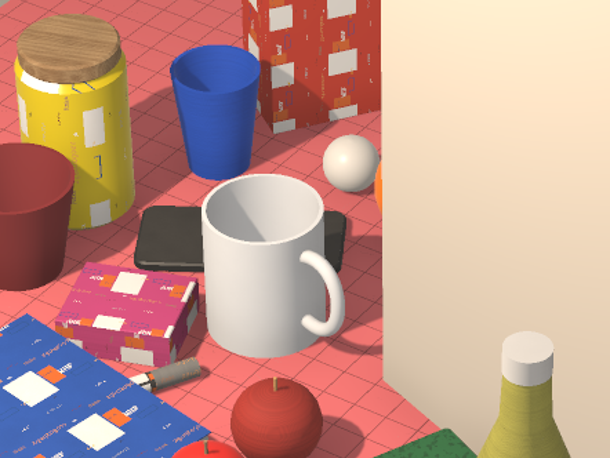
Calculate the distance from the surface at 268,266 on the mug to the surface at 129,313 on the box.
About 0.11m.
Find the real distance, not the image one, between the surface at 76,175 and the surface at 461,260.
About 0.38m.
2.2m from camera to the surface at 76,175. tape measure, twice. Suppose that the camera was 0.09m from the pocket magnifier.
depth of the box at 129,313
About 2.11m.
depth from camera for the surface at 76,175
2.2m.
